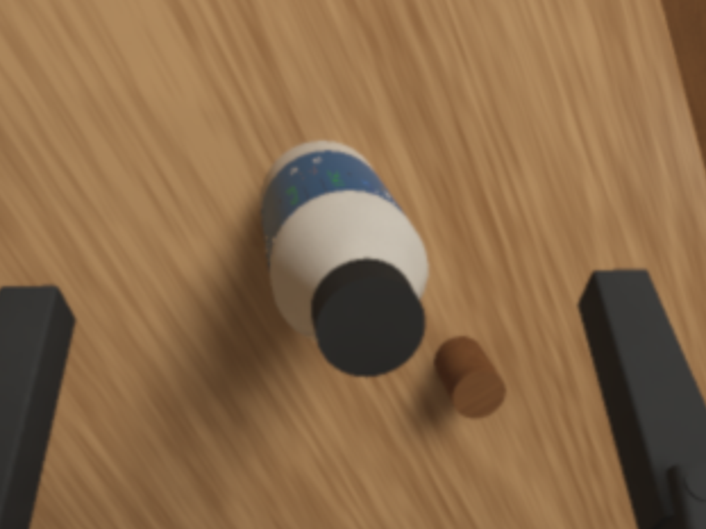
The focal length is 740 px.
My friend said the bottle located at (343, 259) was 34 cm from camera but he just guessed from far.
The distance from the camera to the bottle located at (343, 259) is 20.8 cm.
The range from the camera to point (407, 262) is 21.7 cm.
